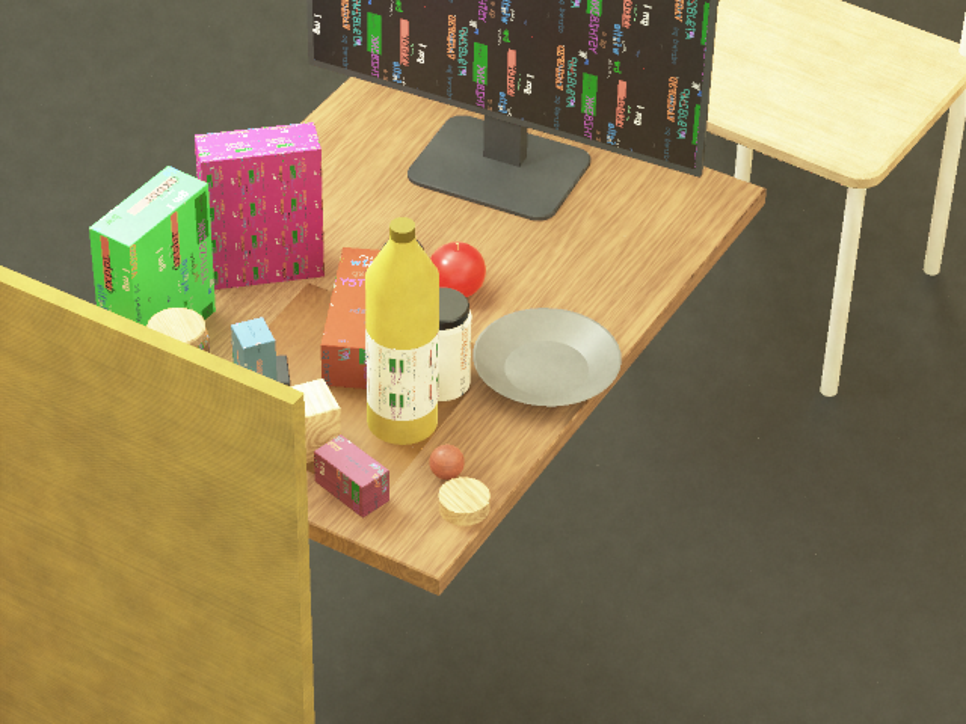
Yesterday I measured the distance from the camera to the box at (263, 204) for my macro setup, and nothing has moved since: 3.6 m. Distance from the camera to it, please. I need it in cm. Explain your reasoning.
Distance = 360.0 cm (your figure)
So the depth is 360.0 cm.
